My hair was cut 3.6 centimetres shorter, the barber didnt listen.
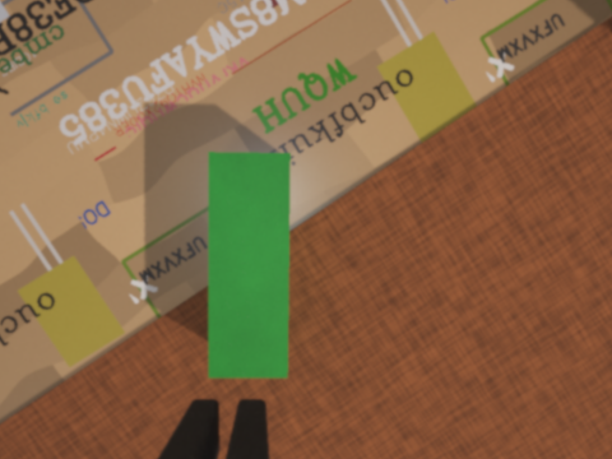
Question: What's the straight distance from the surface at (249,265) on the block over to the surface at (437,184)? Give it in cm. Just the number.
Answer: 12

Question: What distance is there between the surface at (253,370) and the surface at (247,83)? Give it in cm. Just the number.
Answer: 15

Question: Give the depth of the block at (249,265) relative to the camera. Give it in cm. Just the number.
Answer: 22

